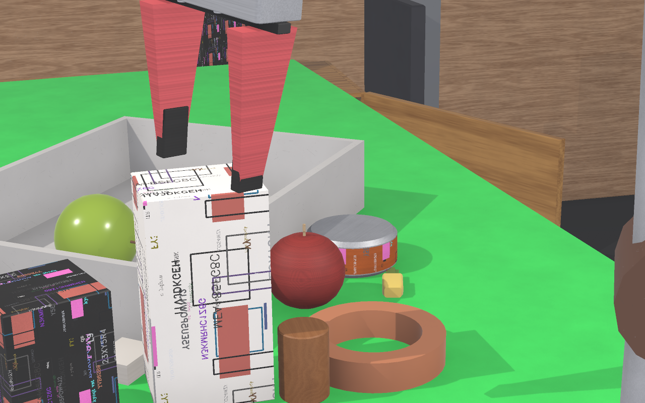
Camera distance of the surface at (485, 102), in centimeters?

388.4

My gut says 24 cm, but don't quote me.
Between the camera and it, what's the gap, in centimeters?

388.4

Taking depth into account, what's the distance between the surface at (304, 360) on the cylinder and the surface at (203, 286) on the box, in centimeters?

8.9

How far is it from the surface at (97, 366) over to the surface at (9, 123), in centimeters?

95.5

